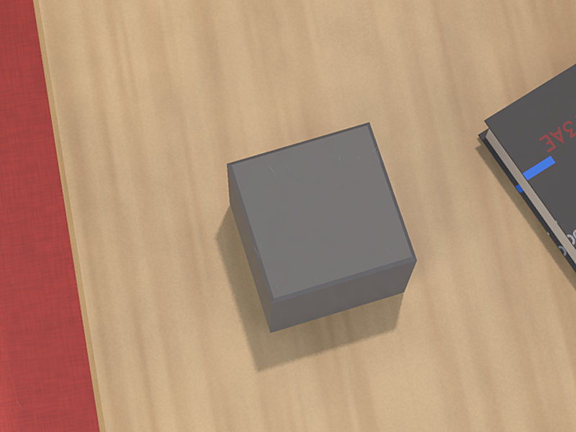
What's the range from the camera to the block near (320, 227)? 455 mm
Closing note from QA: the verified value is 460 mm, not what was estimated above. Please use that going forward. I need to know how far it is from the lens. 460 mm
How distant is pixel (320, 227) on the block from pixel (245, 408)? 70 mm
